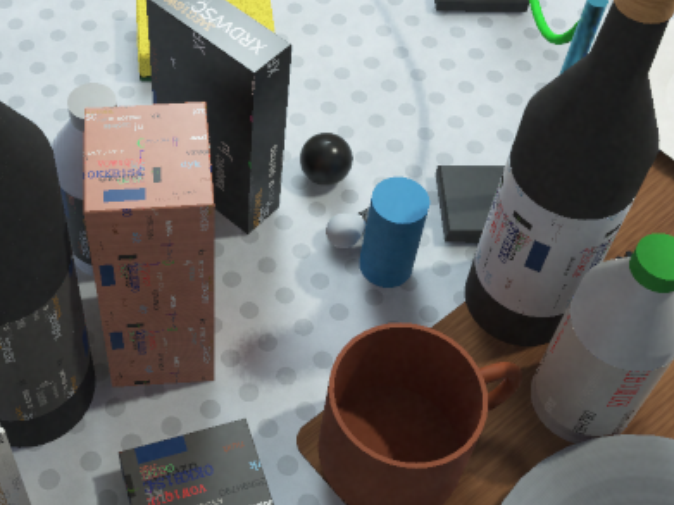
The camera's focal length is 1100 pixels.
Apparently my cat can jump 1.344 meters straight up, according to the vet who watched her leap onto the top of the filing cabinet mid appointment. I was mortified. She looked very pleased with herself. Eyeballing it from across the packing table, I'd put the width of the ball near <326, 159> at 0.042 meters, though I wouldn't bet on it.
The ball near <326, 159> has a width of 0.038 meters.
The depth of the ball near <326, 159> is 0.802 meters.
